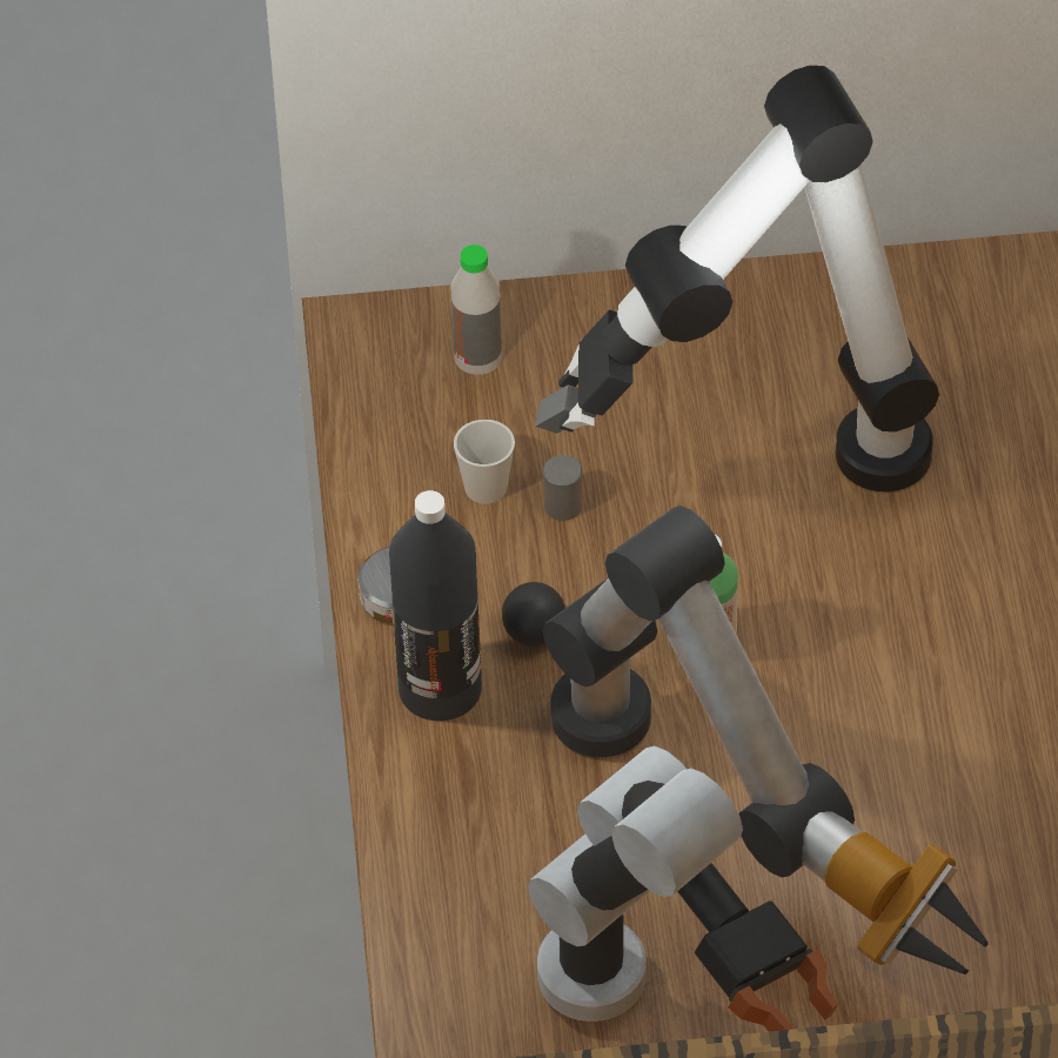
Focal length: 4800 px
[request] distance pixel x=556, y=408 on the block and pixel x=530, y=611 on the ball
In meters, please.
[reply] 0.23
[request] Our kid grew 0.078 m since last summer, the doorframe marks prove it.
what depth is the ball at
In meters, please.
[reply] 5.04
